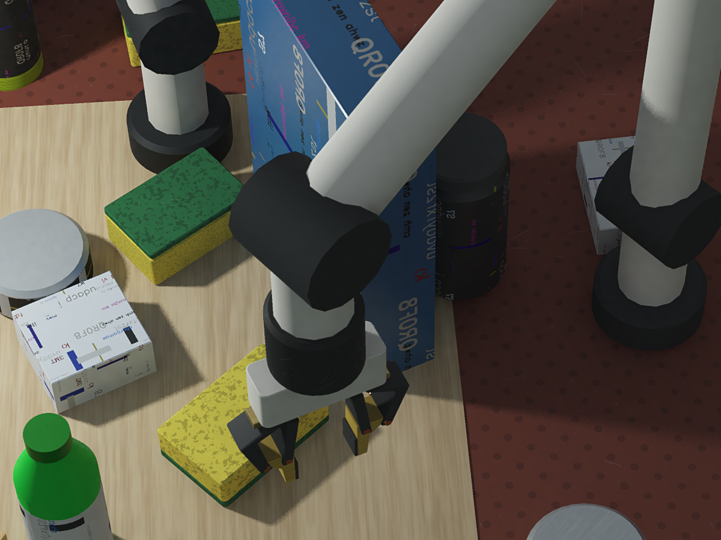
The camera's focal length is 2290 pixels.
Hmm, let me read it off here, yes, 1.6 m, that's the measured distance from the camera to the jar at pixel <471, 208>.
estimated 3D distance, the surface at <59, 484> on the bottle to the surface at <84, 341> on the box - 0.19 m.
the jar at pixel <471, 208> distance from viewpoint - 1.6 m.
